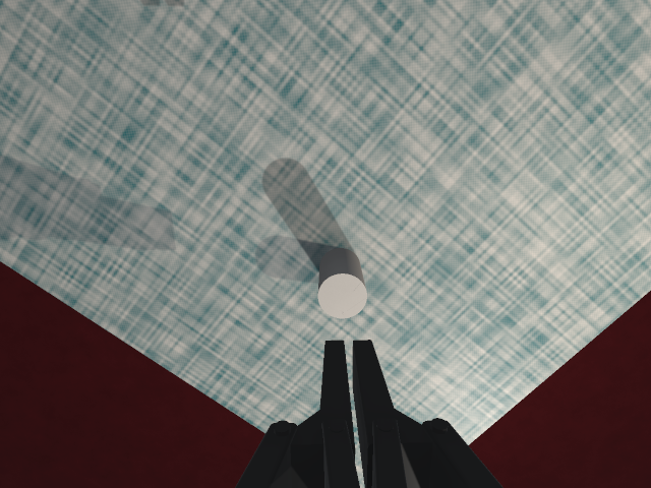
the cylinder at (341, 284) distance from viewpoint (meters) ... 0.228
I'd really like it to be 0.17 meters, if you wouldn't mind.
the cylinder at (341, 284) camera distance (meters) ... 0.228
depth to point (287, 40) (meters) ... 0.233
